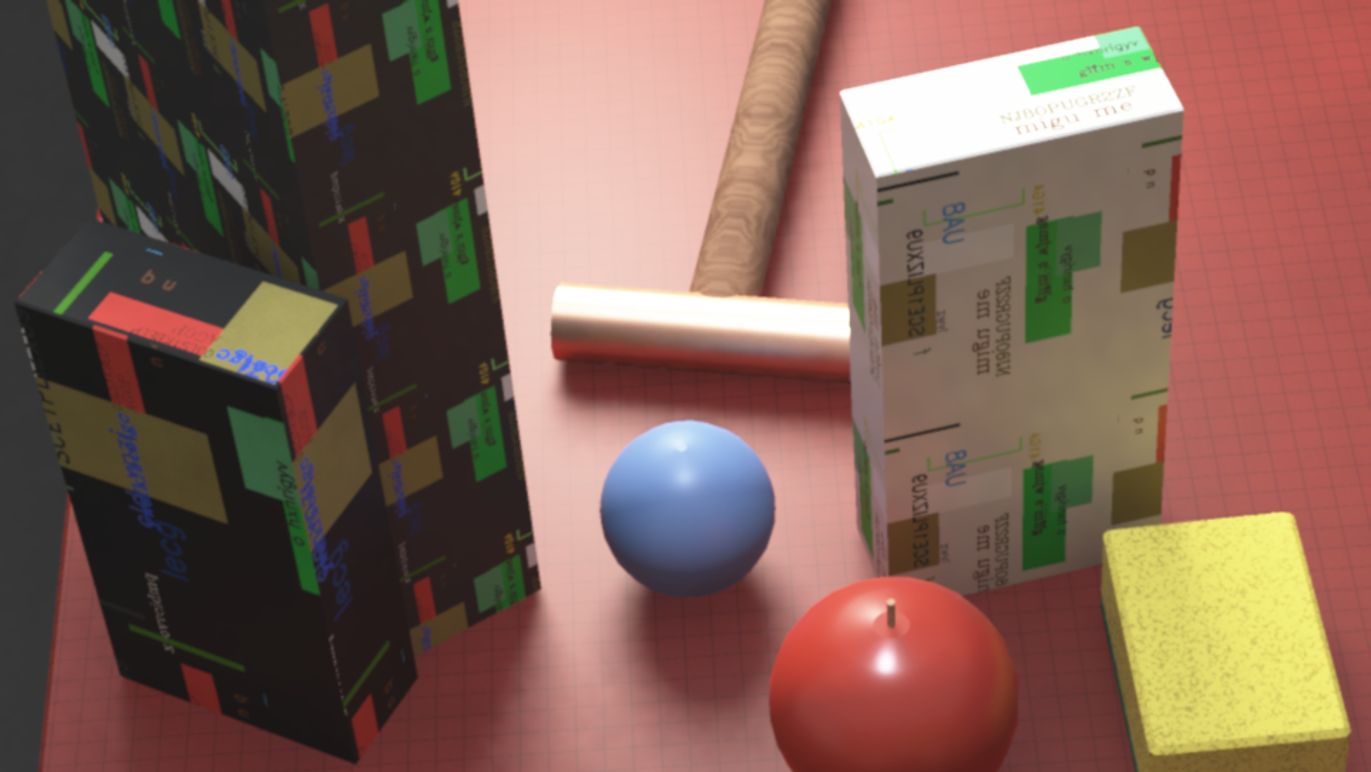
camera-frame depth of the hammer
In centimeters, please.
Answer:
121.5cm
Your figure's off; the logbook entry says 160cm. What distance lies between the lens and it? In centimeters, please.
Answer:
160cm
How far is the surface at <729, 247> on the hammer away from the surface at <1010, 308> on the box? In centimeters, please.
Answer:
25.4cm
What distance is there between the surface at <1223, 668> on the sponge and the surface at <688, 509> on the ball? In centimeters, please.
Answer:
22.8cm
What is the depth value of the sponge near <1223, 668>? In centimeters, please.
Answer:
139cm
